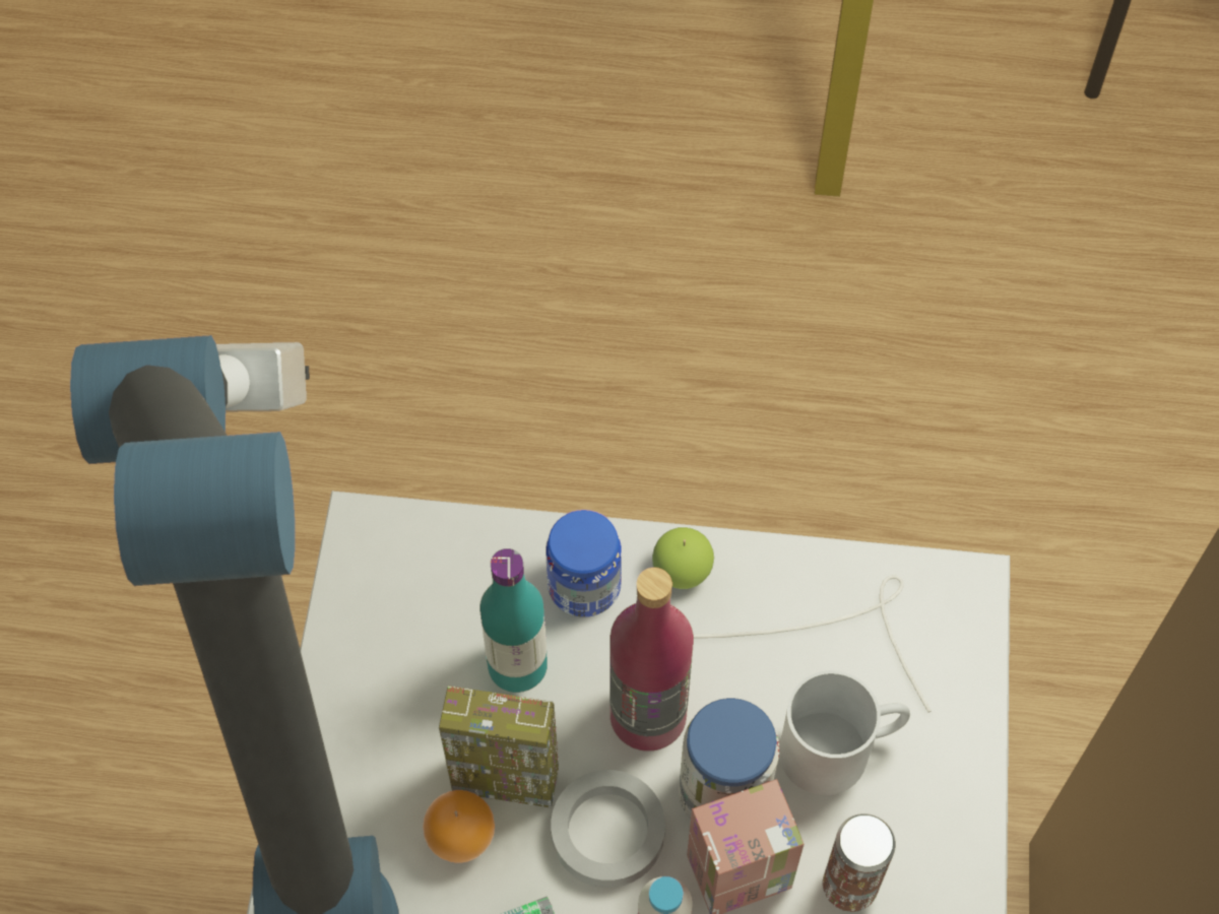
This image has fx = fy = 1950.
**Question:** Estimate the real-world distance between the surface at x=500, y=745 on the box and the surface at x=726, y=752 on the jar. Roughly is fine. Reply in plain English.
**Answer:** About 20cm.

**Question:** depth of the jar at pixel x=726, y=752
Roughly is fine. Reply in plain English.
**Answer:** Its depth is about 175cm.

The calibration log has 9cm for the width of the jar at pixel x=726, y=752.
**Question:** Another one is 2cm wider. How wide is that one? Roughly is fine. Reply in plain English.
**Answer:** Going by the figure you gave, it's 11cm.

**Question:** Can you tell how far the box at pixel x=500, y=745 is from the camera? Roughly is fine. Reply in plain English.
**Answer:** It's 169cm away.

